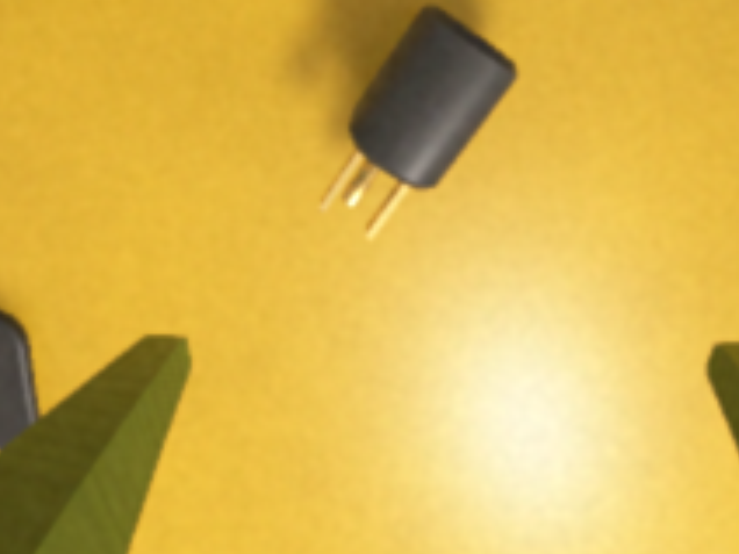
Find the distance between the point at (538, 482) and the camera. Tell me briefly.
22.1 cm, roughly.
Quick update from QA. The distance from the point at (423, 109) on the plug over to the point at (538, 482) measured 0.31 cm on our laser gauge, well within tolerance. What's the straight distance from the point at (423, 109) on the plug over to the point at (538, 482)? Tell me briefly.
Roughly 16.5 cm. The 0.31 cm figure must have the wrong number or unit.
